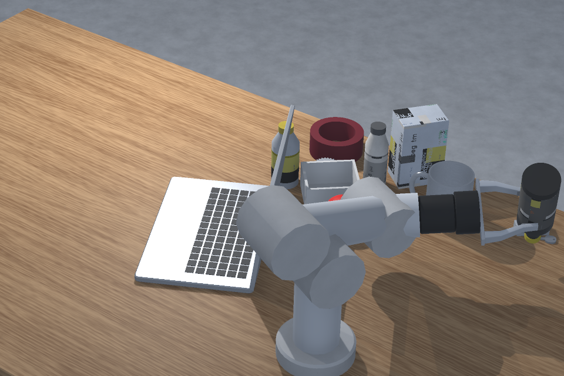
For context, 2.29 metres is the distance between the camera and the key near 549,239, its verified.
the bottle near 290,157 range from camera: 2.37 metres
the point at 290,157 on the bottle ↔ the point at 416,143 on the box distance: 0.25 metres
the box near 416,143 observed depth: 2.36 metres
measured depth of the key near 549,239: 2.29 metres
